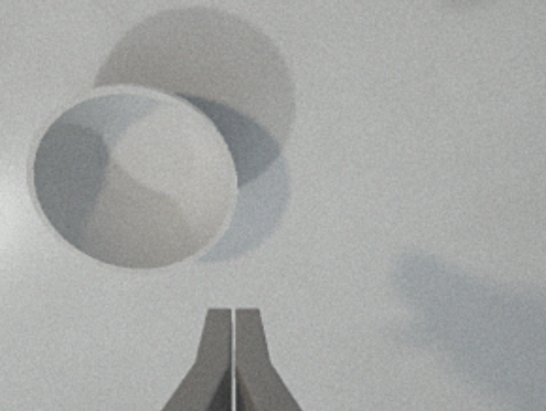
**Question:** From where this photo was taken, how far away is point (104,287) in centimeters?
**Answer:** 27

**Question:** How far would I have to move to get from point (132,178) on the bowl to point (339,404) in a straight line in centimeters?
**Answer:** 19.1

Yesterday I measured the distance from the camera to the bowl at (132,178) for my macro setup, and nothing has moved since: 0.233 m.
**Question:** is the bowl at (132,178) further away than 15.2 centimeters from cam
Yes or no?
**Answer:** Yes.

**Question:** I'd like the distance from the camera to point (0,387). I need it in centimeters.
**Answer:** 30.4

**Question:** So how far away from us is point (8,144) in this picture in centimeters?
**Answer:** 22.5

